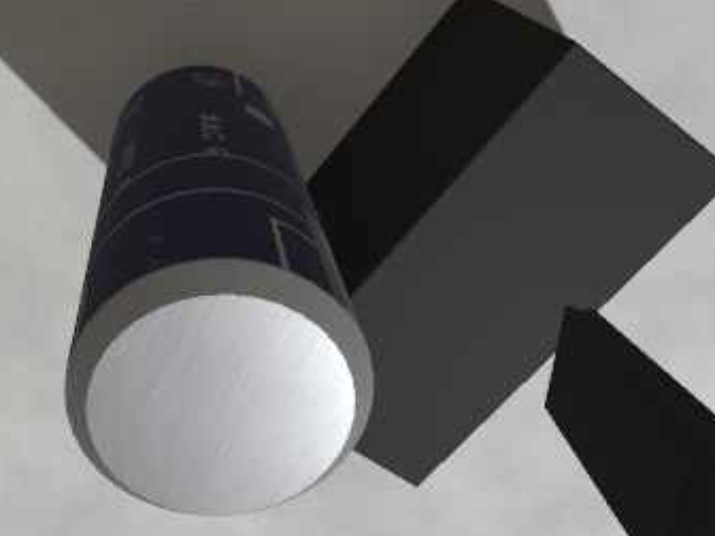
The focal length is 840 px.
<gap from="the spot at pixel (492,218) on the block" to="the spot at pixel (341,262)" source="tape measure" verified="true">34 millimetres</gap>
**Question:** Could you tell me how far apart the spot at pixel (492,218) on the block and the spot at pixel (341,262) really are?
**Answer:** I get 34 millimetres.

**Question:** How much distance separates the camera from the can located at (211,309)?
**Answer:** The camera is 113 millimetres from the can located at (211,309).

